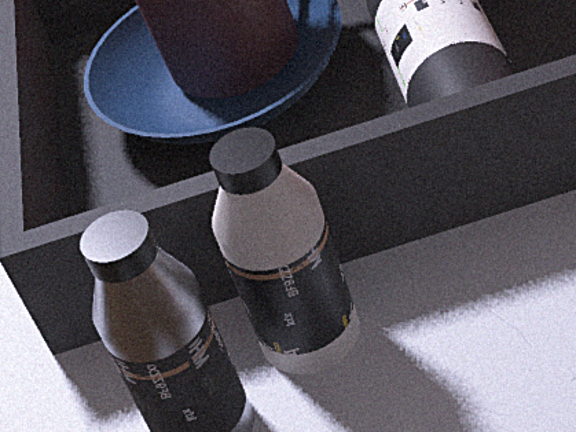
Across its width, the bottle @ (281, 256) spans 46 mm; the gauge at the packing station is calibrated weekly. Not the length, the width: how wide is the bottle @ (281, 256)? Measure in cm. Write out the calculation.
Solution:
True size ≈ 4.6 cm (as stated)
No estimate is needed, so the answer is 4.6 cm.
